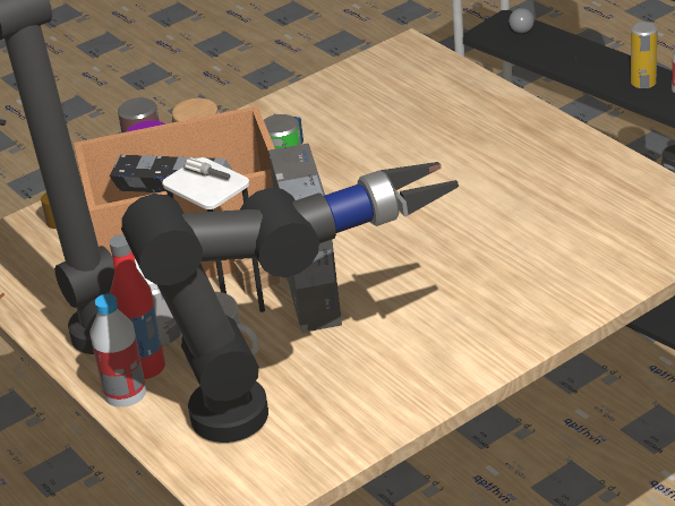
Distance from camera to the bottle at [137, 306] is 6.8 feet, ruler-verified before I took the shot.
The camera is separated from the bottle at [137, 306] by 6.8 feet.
